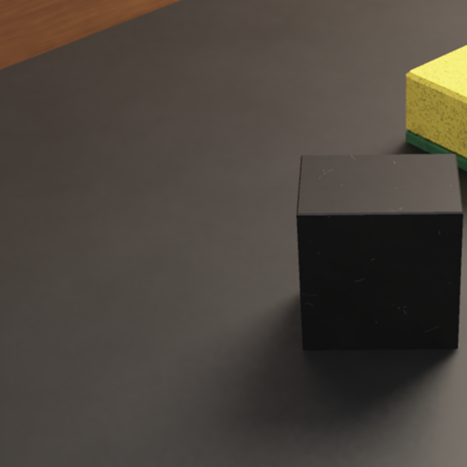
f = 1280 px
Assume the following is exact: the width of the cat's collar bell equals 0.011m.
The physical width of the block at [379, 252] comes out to 0.058m.
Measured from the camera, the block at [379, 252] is 0.454m away.
